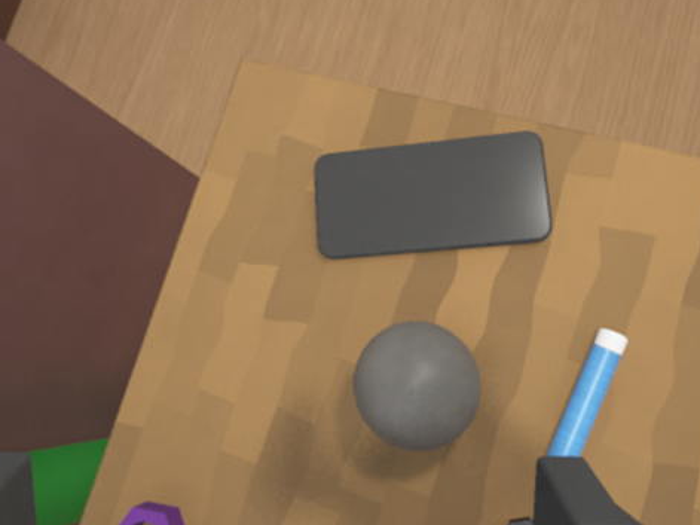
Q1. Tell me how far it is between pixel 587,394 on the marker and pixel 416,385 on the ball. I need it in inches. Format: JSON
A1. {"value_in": 4.2}

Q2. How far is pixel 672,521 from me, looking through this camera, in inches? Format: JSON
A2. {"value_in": 15.3}

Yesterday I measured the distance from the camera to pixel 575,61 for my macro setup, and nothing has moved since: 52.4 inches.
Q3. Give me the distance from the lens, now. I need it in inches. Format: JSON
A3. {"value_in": 52.4}

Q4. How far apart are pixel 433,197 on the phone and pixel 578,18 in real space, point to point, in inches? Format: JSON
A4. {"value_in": 42.4}

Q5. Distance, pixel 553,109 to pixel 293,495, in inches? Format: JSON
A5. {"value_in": 42.5}

